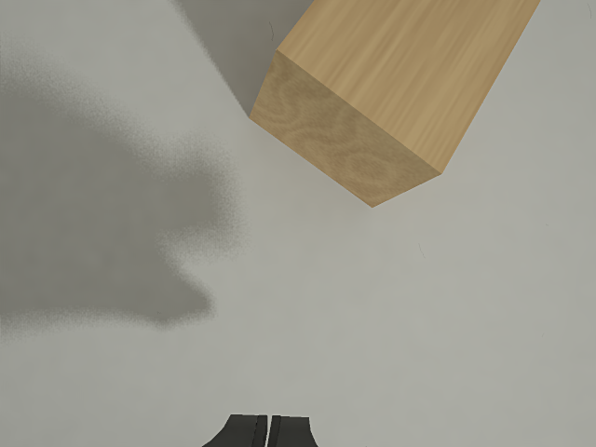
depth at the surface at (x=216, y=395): 6 inches.
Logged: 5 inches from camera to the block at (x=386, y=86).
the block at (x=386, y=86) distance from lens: 5 inches.
